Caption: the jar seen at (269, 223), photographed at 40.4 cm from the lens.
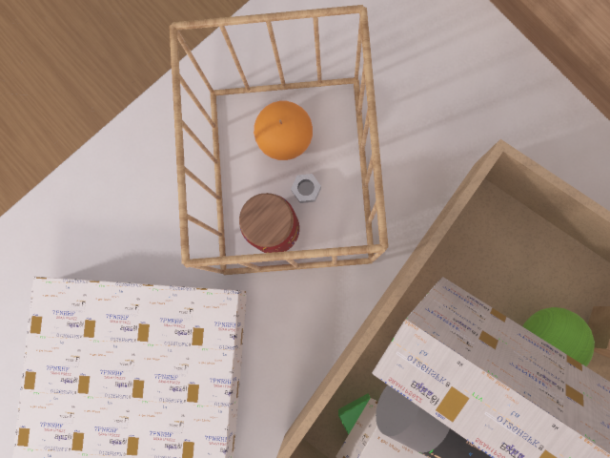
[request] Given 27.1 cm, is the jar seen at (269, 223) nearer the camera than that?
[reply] no
